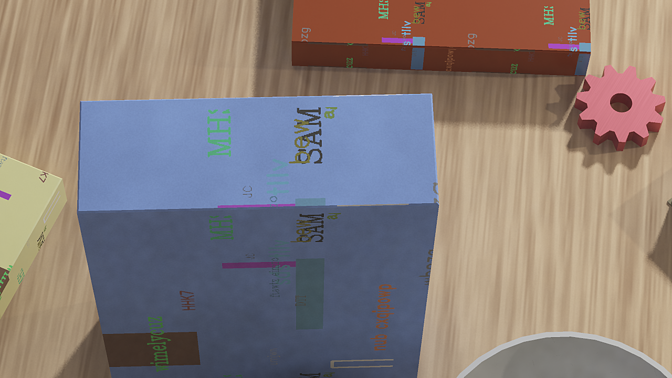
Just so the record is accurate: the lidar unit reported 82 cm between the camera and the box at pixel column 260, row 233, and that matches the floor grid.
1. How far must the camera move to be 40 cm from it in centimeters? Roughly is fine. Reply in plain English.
Going by the figure you gave, it's 42 cm.
